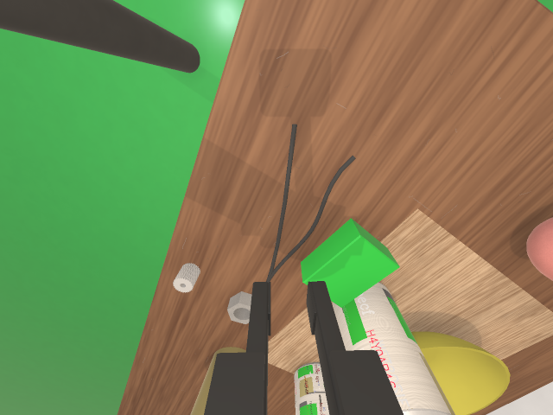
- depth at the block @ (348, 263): 20 centimetres
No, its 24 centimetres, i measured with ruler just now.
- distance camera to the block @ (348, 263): 24 centimetres
